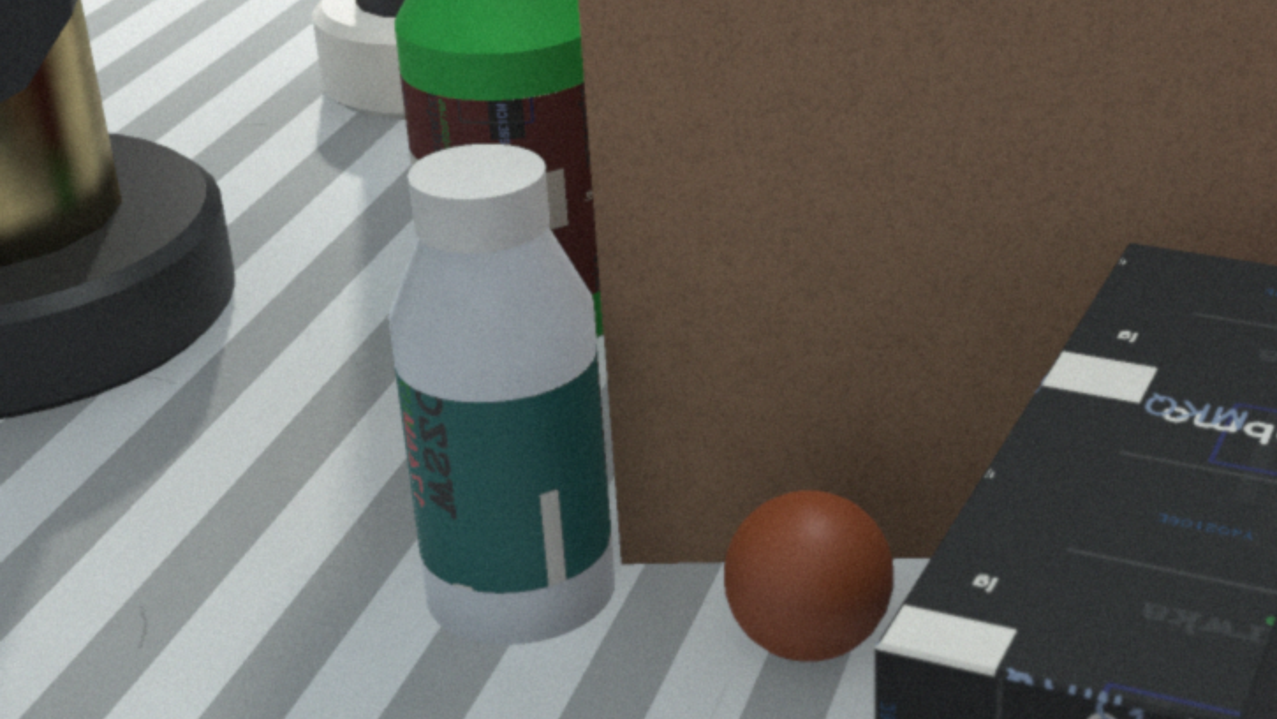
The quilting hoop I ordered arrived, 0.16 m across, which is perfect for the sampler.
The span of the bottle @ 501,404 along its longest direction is 0.12 m.
